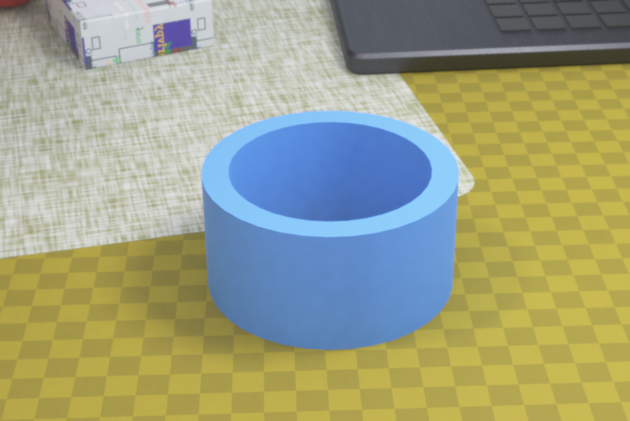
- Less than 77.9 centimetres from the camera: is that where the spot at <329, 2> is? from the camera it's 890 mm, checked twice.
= no
